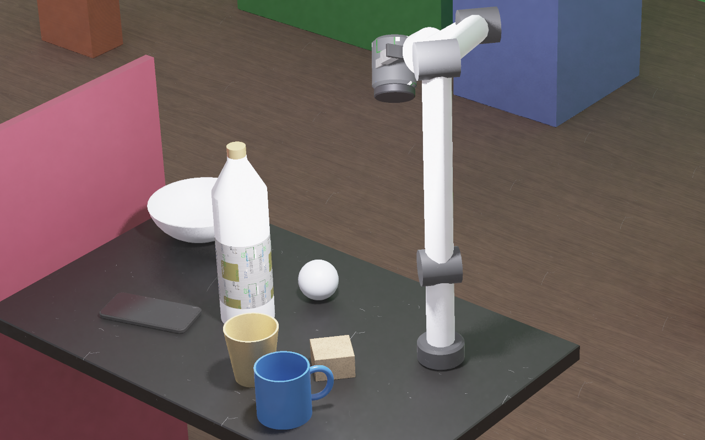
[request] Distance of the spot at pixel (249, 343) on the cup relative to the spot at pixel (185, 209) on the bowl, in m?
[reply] My estimate is 0.58 metres.
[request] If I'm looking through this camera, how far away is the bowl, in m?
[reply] Its depth is about 3.58 metres.
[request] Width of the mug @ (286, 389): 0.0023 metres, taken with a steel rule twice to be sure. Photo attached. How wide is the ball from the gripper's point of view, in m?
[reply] Around 0.07 metres across.
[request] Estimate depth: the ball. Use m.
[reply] About 3.28 metres from the camera.
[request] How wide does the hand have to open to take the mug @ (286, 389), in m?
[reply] It looks closer to 0.12 metres, so I'd double-check that 0.0023 metres.
